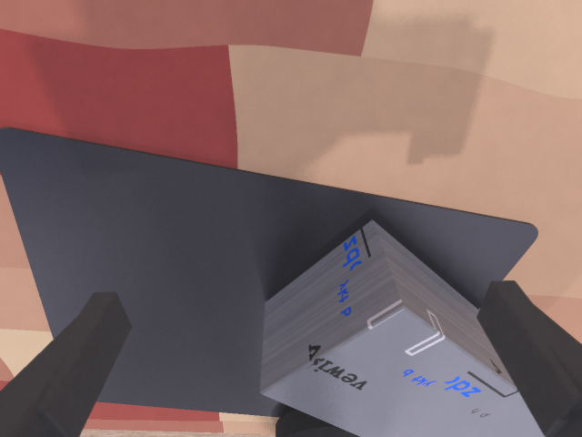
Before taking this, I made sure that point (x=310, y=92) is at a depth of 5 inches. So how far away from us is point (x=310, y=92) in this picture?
5 inches.

